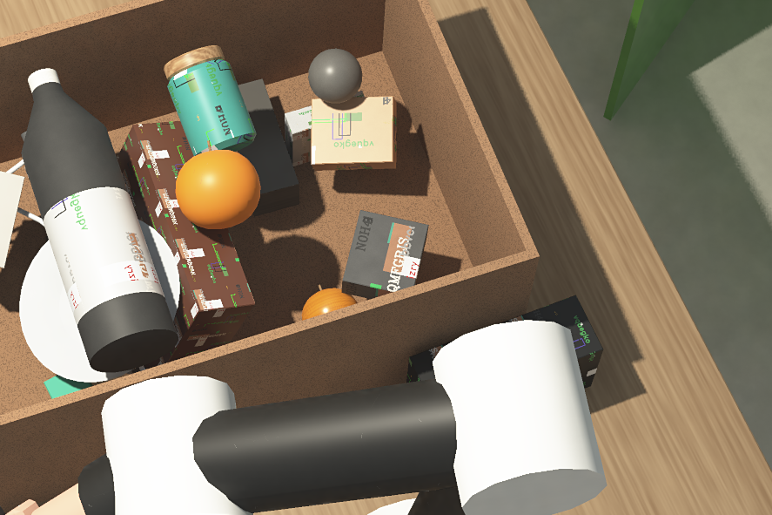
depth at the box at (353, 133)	2.04 m.
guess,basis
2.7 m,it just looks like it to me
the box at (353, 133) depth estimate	2.04 m.
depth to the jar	1.91 m.
